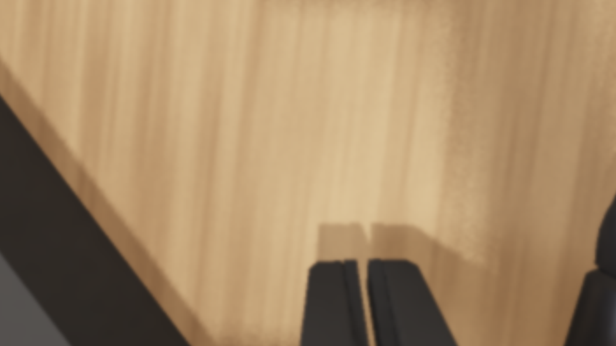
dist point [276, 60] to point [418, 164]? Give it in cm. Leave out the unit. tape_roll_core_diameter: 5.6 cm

2

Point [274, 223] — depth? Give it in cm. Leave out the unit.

9.9

